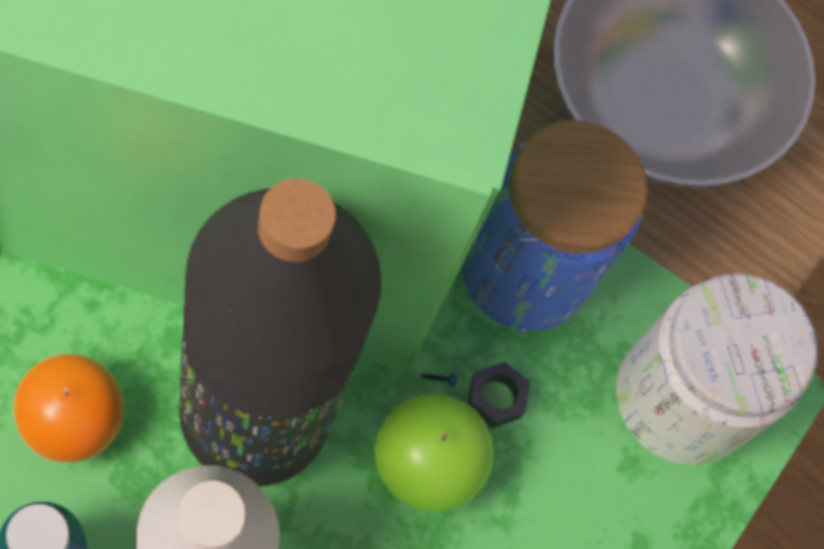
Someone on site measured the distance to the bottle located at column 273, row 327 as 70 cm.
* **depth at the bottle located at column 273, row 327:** 70 cm
